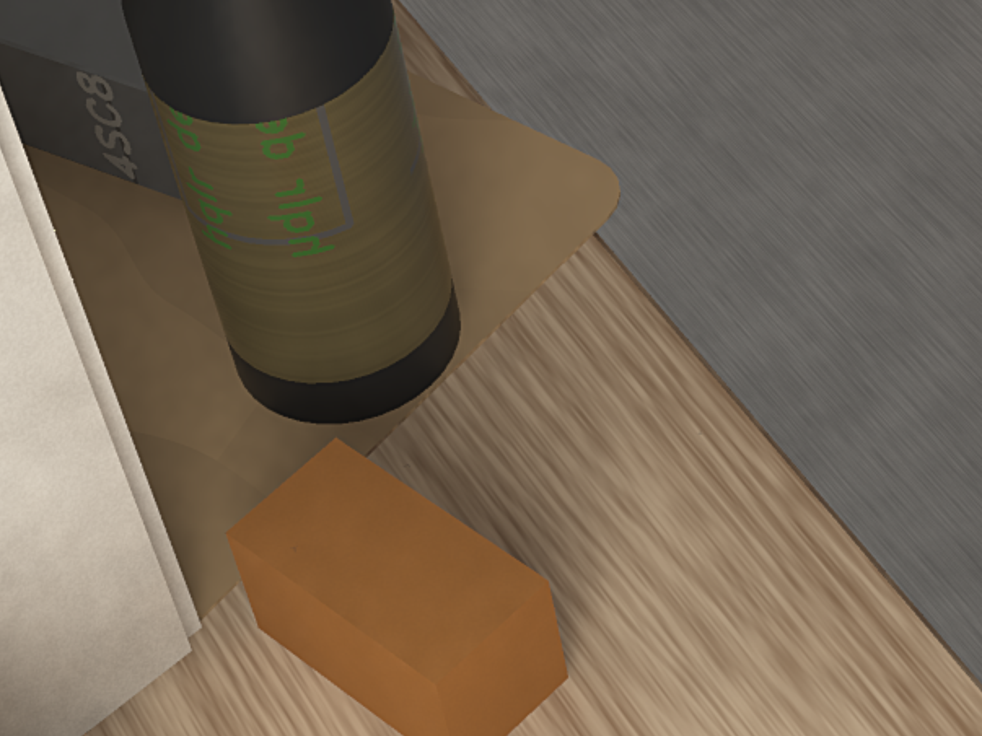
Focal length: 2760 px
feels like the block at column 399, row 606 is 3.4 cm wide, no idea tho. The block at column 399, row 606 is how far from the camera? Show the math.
Real size: about 4.7 cm
Edges: (337, 685), (459, 521)
Size in pixels = sqrt((459 - 337)^2 + (685 - 521)^2) = 204 px
Distance from the camera = focal length * real size / size in pixels = 2760 * 4.7 / 204 = 63.6 cm
